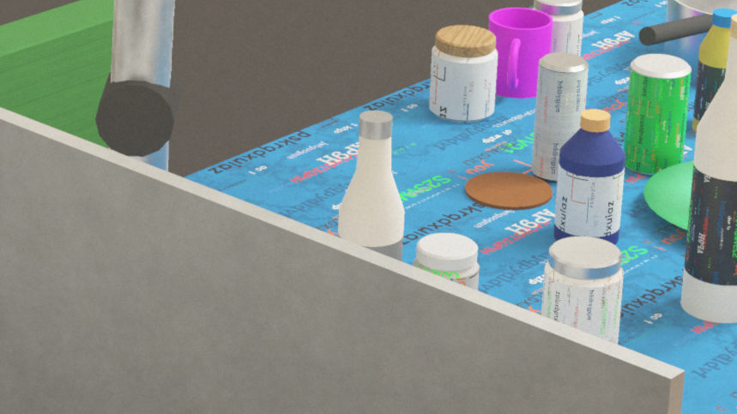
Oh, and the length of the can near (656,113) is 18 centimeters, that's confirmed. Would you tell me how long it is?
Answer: 18 centimeters
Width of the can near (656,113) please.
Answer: about 9 centimeters
